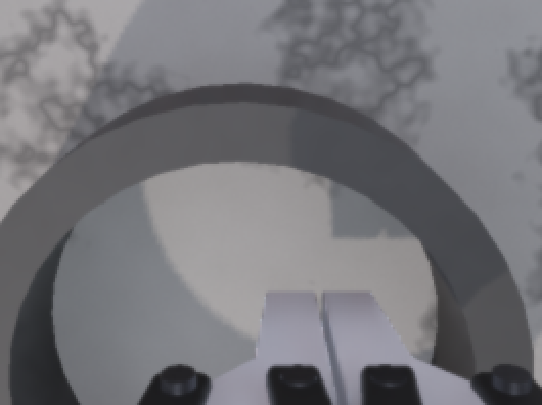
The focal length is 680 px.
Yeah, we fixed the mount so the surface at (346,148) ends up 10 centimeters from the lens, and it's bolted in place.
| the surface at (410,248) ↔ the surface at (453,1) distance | 4.5 centimeters |
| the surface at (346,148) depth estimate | 10 centimeters |
